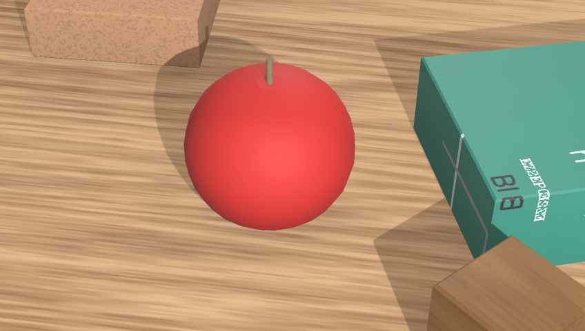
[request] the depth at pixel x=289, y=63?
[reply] 19 inches
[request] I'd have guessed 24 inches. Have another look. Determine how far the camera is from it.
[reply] 19 inches
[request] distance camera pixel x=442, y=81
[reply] 16 inches
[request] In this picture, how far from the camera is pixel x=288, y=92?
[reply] 15 inches
